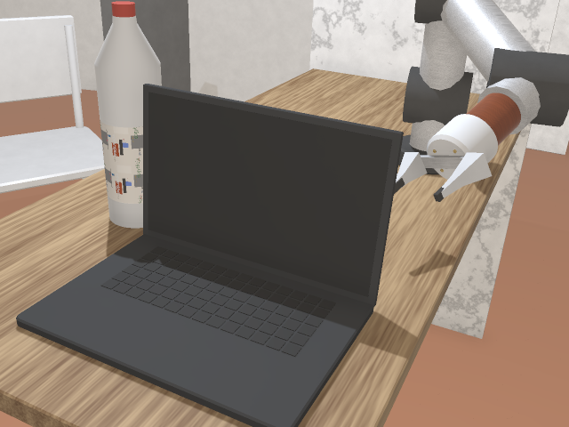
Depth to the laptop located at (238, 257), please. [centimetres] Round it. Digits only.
80
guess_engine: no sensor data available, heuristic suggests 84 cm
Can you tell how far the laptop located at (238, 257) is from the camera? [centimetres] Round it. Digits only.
80
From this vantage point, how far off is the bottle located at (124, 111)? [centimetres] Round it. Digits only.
82
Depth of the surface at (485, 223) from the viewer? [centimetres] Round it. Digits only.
179
